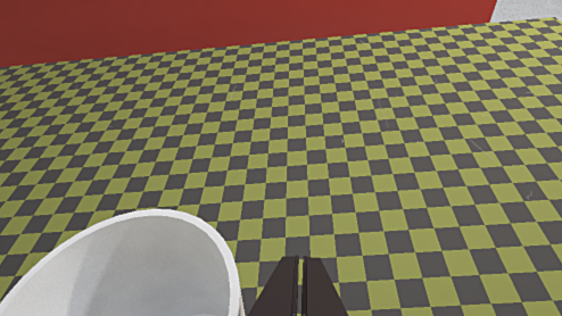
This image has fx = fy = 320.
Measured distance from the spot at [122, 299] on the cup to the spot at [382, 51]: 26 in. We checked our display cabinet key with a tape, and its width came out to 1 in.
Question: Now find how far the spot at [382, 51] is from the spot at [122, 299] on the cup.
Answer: 26 in

